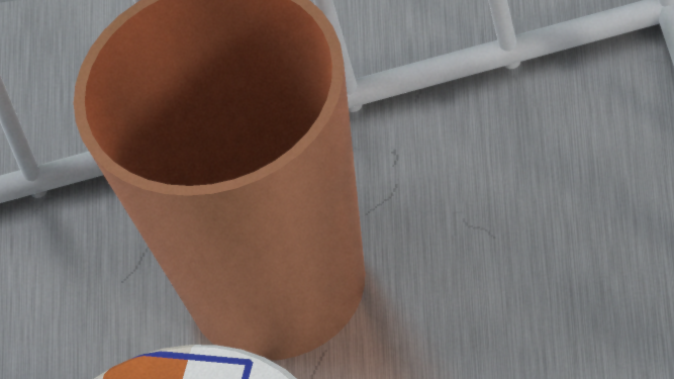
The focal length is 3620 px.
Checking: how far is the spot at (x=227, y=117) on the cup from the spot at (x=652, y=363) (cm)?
13.4 cm
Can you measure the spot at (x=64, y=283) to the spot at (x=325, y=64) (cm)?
12.1 cm
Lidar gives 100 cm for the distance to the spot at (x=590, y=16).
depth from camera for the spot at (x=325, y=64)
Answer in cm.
91.8 cm
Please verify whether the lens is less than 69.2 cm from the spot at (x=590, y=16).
no
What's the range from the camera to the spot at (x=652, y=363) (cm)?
94 cm
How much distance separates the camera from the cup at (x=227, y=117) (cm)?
95.8 cm
